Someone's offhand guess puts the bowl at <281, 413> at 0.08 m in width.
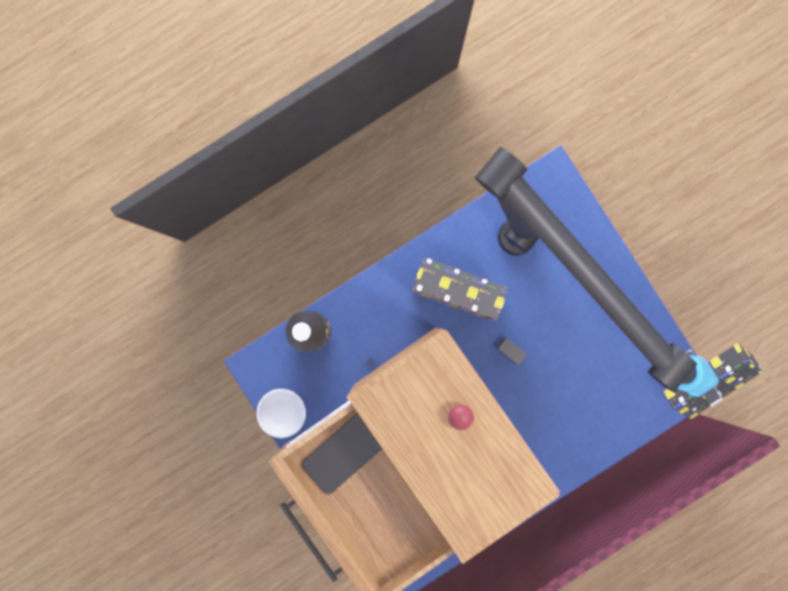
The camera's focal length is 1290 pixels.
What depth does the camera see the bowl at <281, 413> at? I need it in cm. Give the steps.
Real size: about 9.2 cm
Edge pixels: (257, 413), (304, 413)
Size in the image = 304 - 257 = 47 px
Distance from the camera = focal length * real size / size in the image = 1290 * 9.2 / 47 = 252.5 cm
